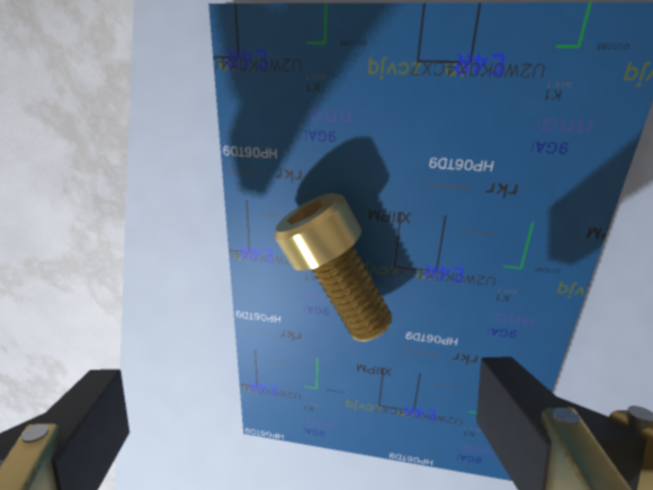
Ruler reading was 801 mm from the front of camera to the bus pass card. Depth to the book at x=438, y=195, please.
I'd estimate 135 mm.
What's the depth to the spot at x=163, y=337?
I'd say 198 mm.
